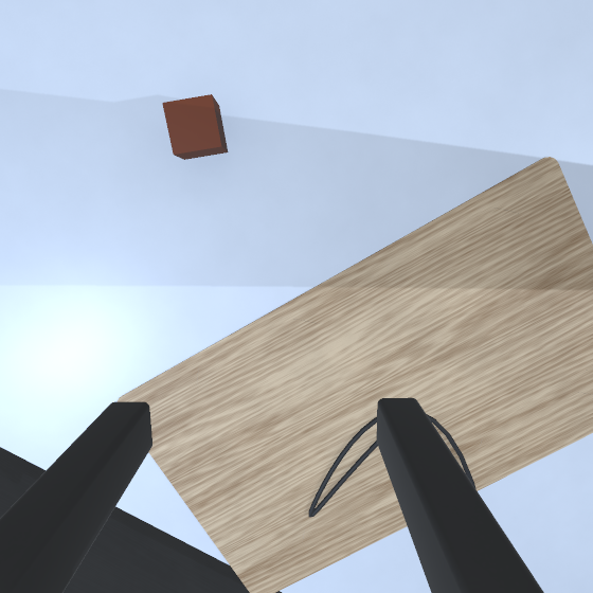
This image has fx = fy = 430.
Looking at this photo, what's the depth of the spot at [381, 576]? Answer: 15.3 inches from the camera.
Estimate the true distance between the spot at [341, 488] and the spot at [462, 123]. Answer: ~12 inches
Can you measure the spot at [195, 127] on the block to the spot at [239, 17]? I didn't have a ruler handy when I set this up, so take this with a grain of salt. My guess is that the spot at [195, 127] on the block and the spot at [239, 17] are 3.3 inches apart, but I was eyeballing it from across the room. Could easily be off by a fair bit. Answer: About 3.4 inches.
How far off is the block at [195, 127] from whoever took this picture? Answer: Approximately 10.9 inches.
